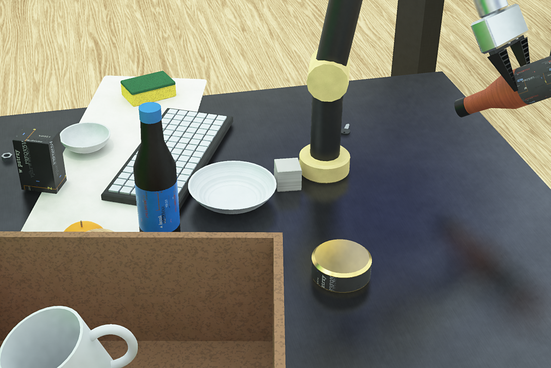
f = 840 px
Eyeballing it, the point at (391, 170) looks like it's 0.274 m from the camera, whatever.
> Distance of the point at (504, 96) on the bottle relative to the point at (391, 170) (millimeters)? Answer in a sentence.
Between the point at (504, 96) on the bottle and the point at (391, 170), the distance is 236 millimeters.
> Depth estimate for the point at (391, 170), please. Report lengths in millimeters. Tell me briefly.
The point at (391, 170) is at a depth of 1430 millimeters.
